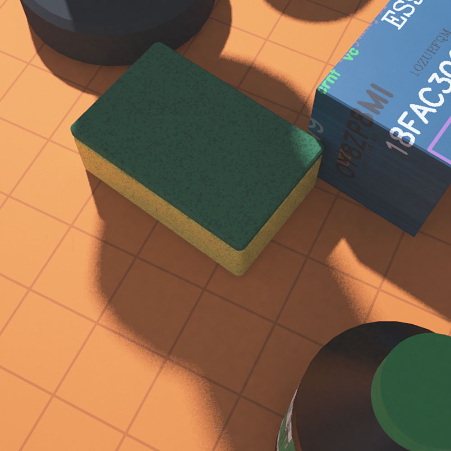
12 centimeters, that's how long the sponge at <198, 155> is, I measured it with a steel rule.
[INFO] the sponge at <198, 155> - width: 8 centimeters
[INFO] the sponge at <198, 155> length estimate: 12 centimeters
